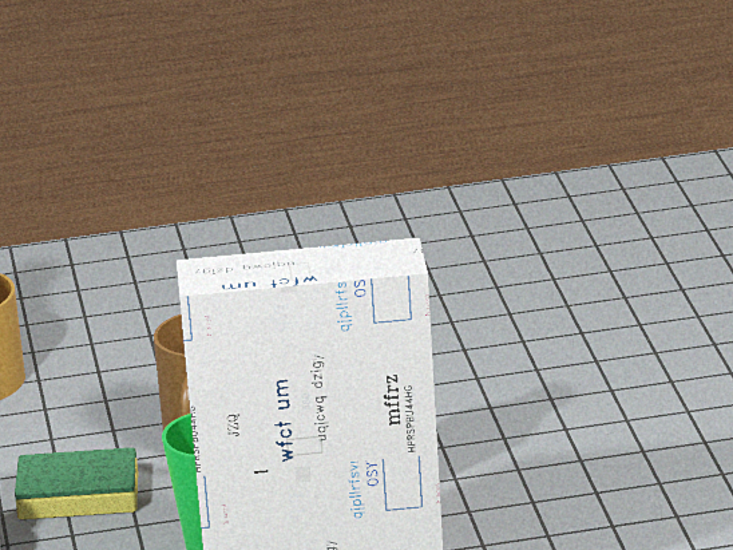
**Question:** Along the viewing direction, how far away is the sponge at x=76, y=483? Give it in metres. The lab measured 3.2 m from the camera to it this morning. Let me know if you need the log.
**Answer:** 3.2 m.

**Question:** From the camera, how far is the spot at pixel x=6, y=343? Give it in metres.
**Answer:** Approx. 3.39 m.

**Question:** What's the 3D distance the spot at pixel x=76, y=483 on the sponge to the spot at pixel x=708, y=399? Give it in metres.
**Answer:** Approx. 0.62 m.

